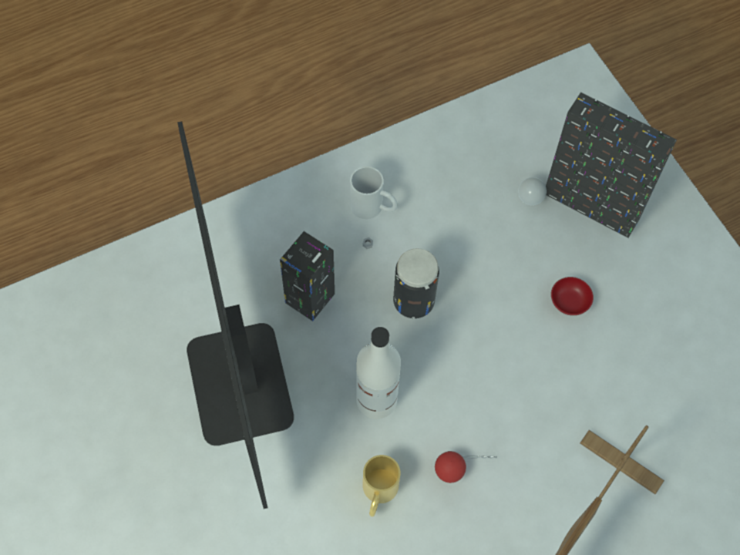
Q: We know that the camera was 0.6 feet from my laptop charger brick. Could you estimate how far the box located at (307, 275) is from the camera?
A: 6.5 feet.
